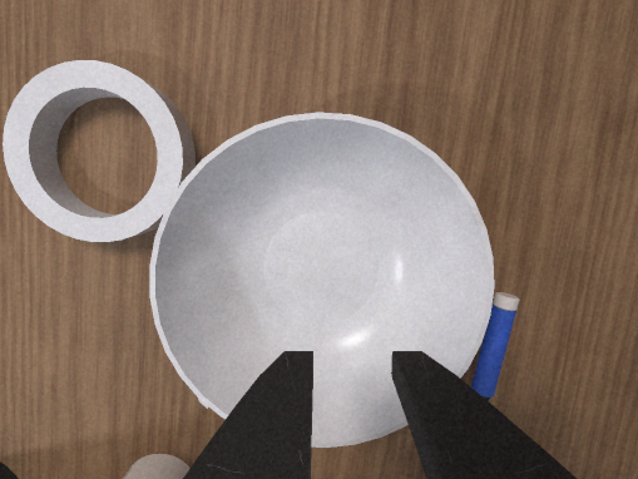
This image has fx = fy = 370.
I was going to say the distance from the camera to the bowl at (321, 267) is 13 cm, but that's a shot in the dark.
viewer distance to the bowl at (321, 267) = 25 cm
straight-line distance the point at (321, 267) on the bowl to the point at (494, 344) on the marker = 13 cm
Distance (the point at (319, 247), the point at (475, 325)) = 11 cm
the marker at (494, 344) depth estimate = 25 cm
